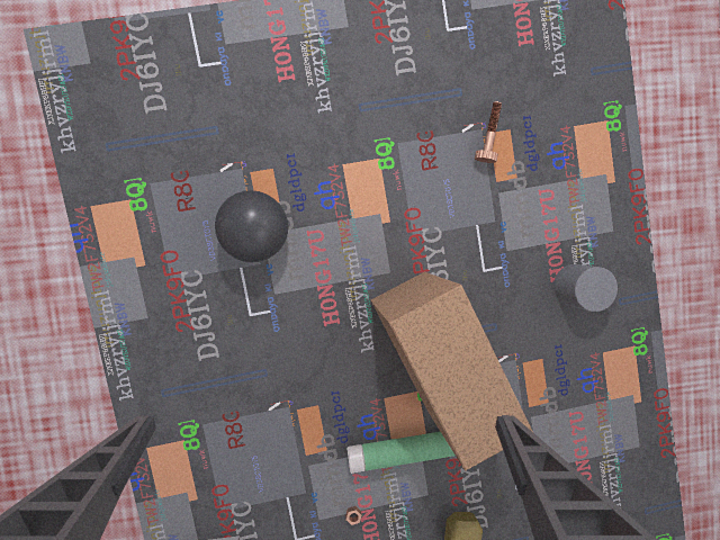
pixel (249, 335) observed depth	297 mm
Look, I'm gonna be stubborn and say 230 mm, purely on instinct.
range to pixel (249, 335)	297 mm
